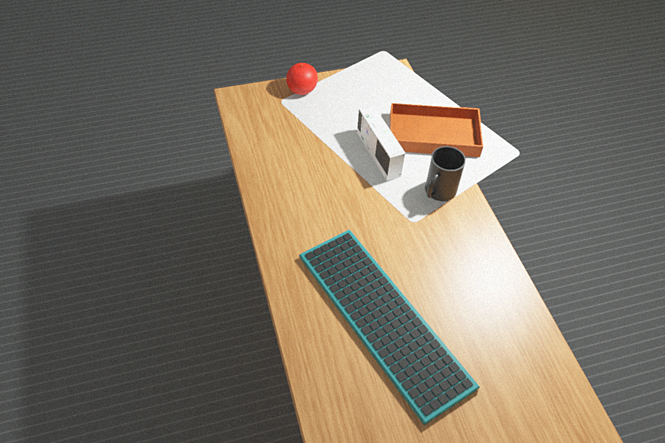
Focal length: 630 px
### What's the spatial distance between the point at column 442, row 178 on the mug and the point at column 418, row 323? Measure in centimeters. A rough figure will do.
35 centimetres

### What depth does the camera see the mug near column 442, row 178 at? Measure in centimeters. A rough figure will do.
141 centimetres

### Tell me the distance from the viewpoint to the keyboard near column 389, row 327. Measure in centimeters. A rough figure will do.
124 centimetres

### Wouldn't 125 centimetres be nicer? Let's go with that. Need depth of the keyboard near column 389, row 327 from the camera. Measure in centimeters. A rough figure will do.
124 centimetres

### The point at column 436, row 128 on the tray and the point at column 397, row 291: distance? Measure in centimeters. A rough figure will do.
52 centimetres

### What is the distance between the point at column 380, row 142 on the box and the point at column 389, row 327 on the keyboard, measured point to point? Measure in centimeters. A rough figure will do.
45 centimetres

